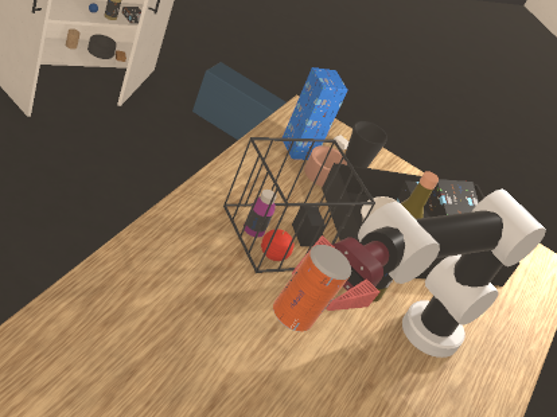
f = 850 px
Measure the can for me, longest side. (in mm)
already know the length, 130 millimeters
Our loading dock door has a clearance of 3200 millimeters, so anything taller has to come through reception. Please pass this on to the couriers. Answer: 130 mm
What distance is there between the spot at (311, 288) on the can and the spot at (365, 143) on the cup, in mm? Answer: Roughly 840 mm
